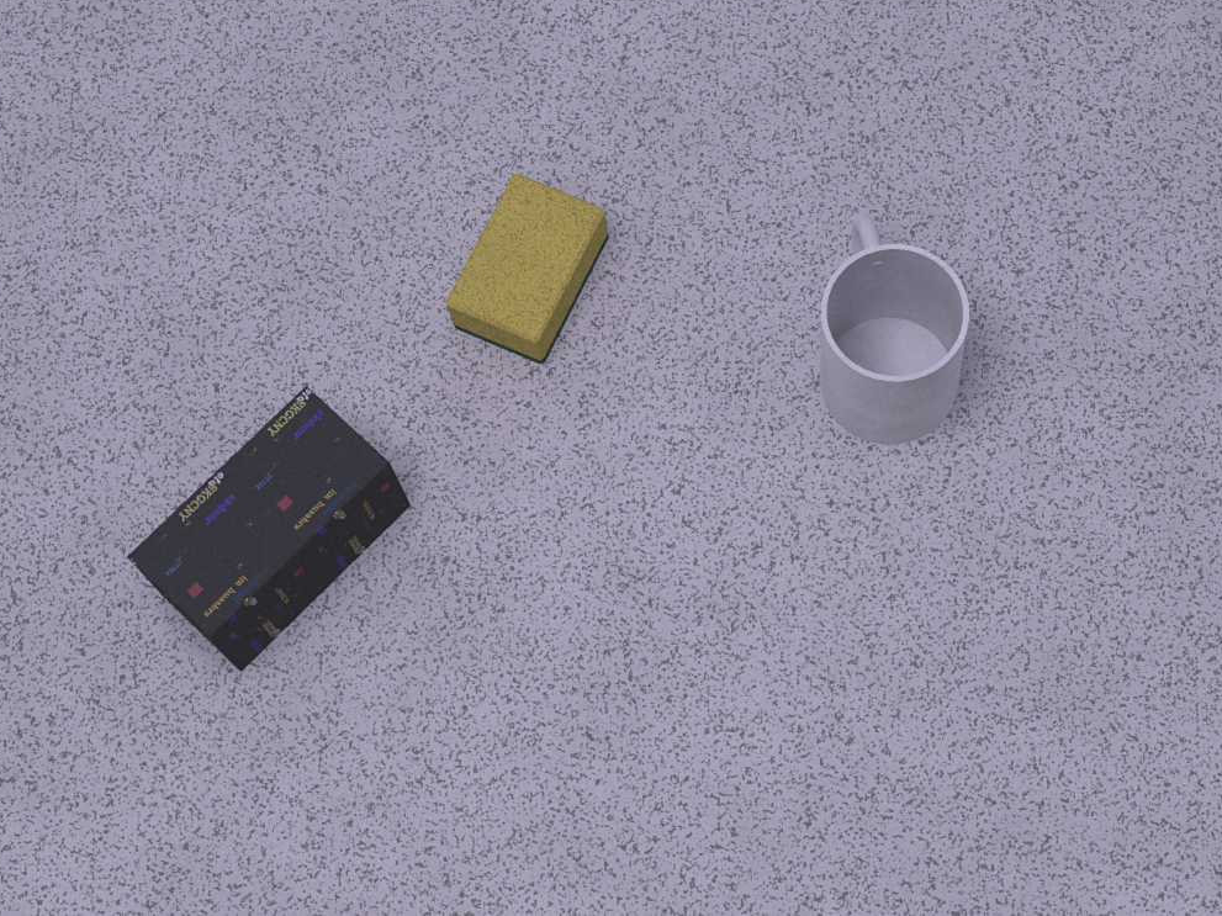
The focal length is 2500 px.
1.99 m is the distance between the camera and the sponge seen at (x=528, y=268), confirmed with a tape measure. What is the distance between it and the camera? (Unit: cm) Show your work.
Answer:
Distance from the camera ~ 199.0 cm (given)
There's nothing to calculate: the depth is 199.0 cm.
